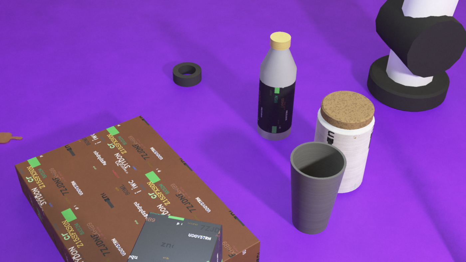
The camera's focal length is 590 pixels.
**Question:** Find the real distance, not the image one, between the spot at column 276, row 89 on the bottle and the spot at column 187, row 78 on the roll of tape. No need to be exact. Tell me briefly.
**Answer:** About 22 centimeters.

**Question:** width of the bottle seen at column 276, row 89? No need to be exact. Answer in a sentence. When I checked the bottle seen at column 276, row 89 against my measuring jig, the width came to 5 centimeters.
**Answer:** The stated value is 5 centimeters.

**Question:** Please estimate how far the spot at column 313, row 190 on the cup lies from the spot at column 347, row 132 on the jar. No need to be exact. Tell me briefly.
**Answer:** 9 centimeters

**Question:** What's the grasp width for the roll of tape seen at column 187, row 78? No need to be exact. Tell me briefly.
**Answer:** 5 centimeters

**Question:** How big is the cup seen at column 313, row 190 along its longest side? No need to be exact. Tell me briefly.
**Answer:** 12 centimeters end to end.

